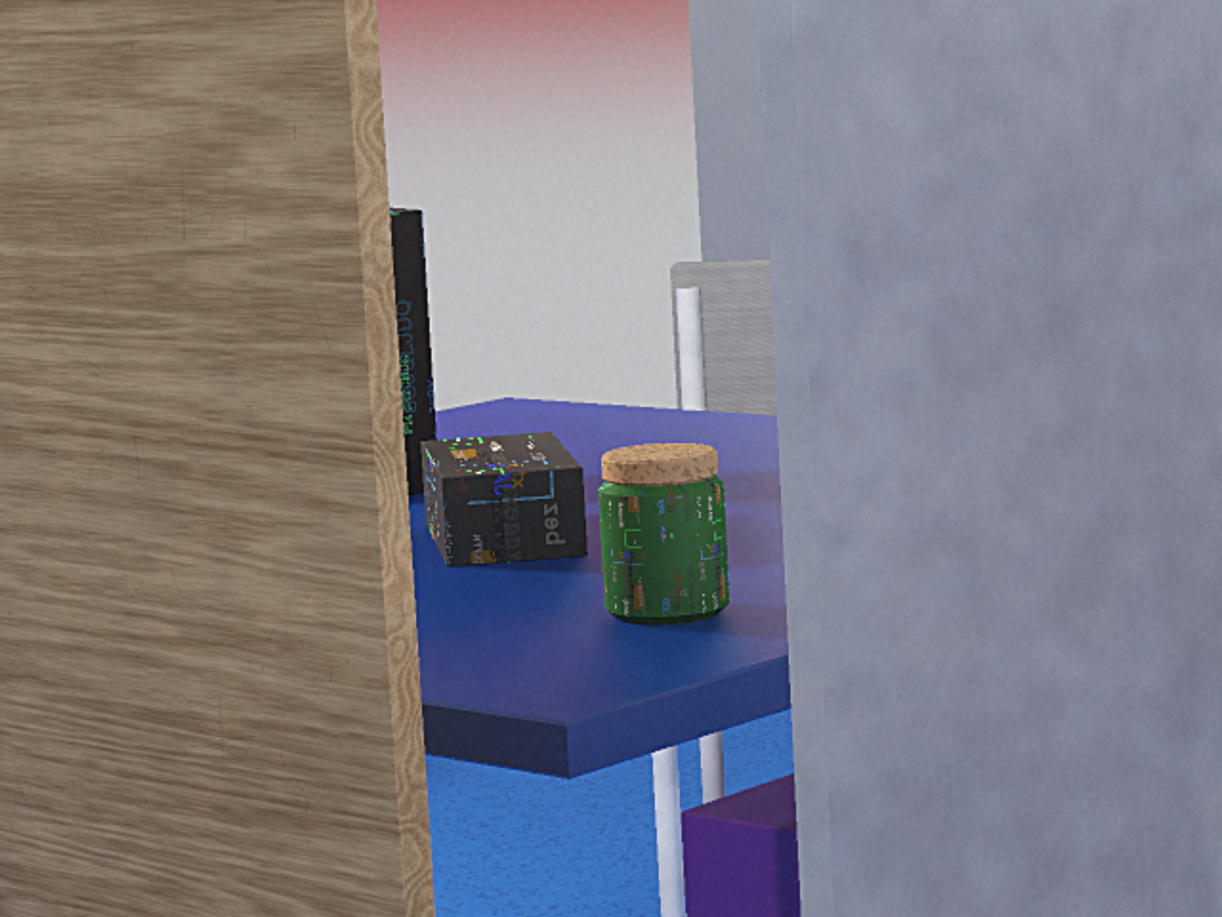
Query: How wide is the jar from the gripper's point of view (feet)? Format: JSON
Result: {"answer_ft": 0.2}
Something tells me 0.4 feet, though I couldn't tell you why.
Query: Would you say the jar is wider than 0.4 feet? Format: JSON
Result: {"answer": false}
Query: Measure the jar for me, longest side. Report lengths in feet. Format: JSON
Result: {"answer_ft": 0.3}
